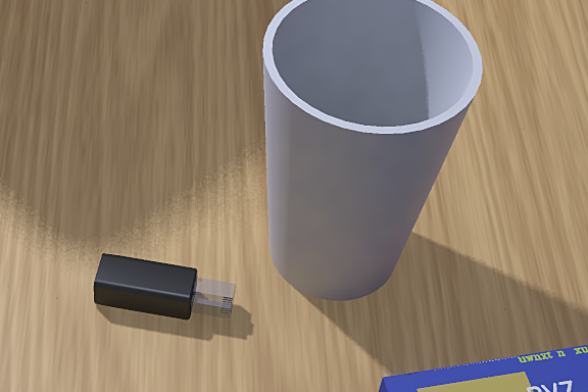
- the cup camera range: 38.5cm.
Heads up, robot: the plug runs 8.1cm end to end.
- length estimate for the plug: 8.1cm.
